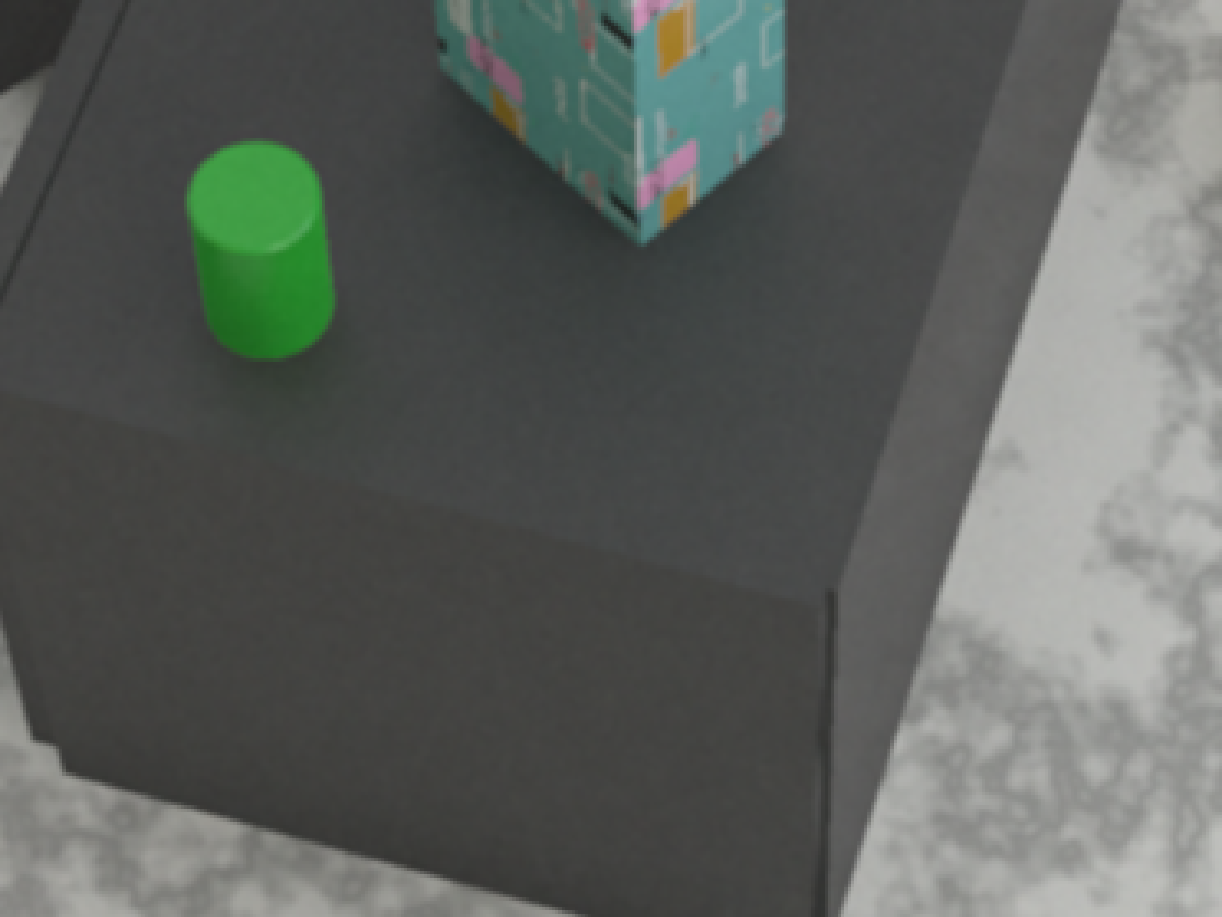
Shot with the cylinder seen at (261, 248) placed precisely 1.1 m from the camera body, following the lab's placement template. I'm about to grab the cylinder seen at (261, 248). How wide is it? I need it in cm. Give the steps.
Depth = 110.0 cm (from the question)
Edges: (200, 260), (323, 239)
Apparent size = sqrt((323 - 200)^2 + (260 - 239)^2) = 125 px
Focal length: about 5250 px
Real size = depth * apparent size / focal length = 110.0 * 125 / 5250 = 2.6 cm
